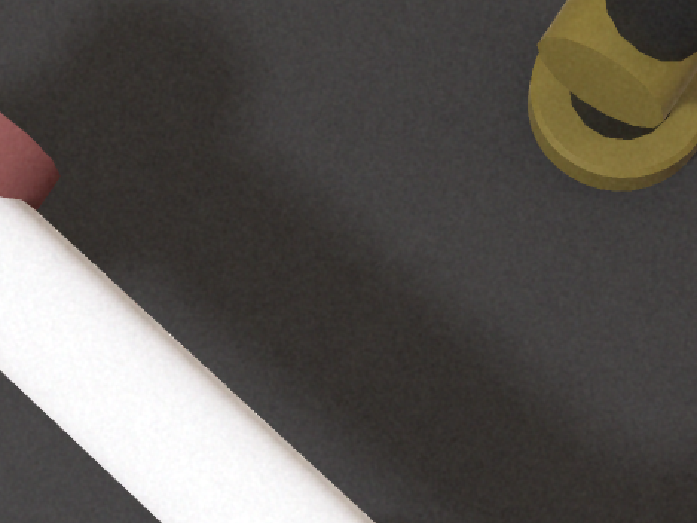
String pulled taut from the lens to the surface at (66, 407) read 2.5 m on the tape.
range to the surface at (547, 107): 2.95 m.
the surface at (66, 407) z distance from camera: 2.5 m.
